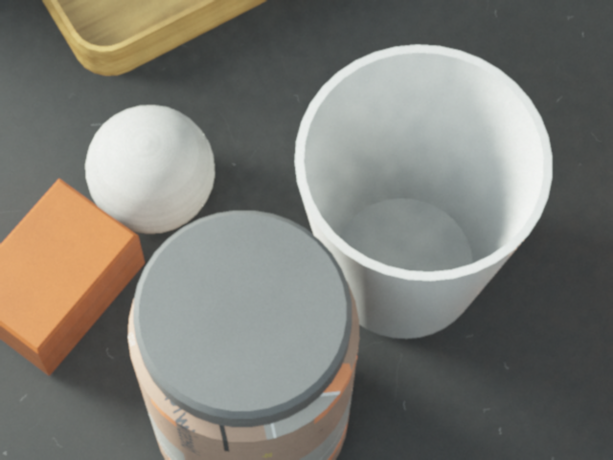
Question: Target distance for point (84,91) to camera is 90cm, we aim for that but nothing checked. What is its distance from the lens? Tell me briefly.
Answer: 69.2cm, roughly.

